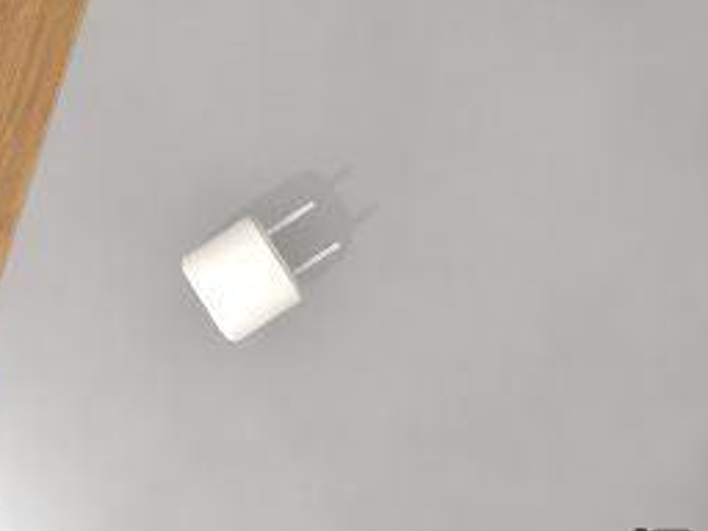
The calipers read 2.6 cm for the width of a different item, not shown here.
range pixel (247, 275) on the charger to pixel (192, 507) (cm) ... 7
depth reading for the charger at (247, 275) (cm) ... 25.8
